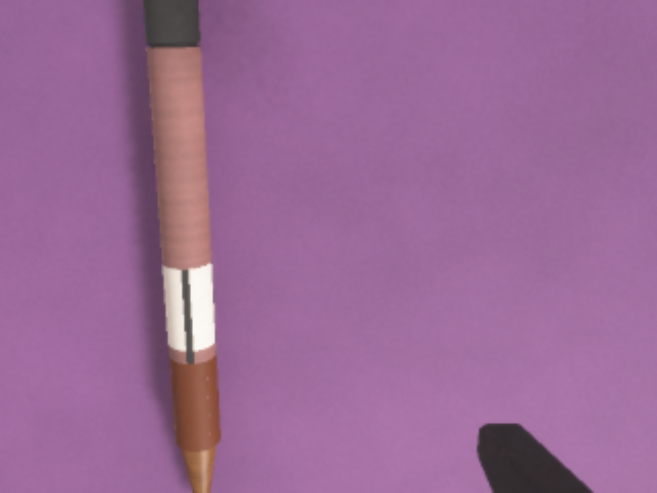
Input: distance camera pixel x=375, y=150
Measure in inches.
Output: 5.6 inches.
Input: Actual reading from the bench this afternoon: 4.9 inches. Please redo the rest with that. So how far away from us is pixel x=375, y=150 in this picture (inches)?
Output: 4.9 inches.
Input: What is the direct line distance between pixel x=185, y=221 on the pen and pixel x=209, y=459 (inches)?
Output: 2 inches.
